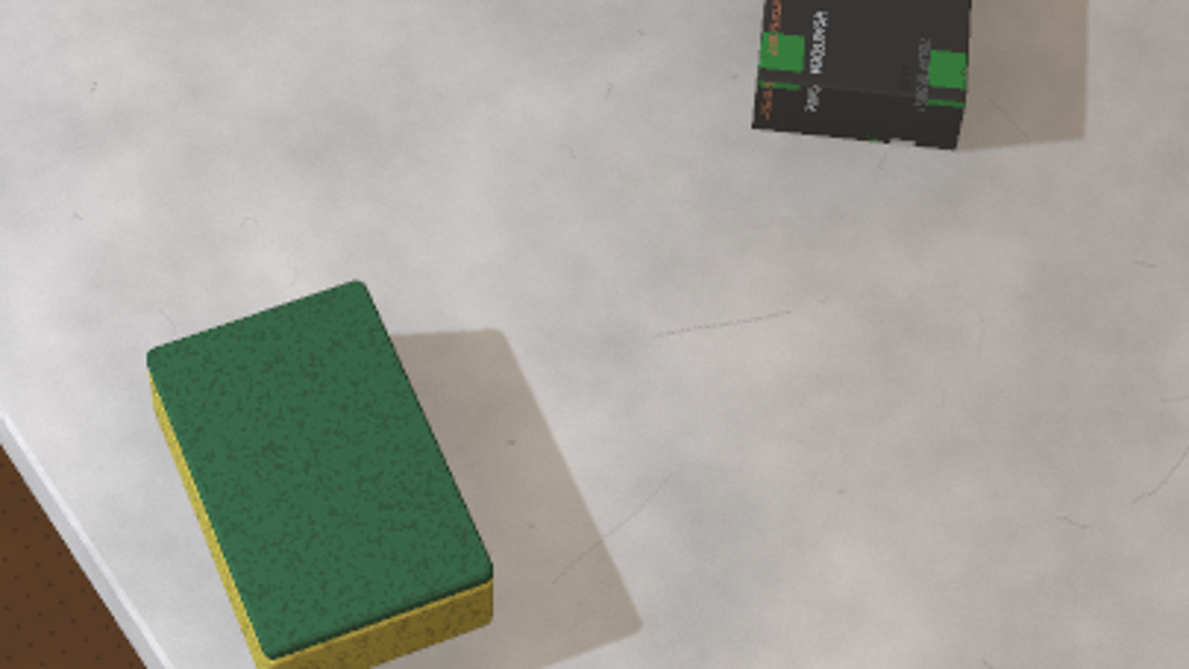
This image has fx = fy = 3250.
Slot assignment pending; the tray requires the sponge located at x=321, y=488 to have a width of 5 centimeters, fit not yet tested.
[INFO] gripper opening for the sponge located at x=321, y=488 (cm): 8
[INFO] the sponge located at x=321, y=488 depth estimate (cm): 97
